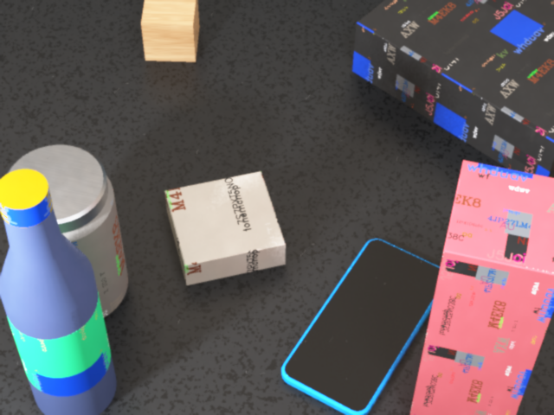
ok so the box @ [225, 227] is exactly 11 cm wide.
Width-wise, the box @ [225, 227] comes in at 11 cm.
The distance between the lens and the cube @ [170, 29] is 139 cm.
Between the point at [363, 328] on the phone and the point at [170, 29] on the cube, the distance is 45 cm.
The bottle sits 97 cm from the camera.
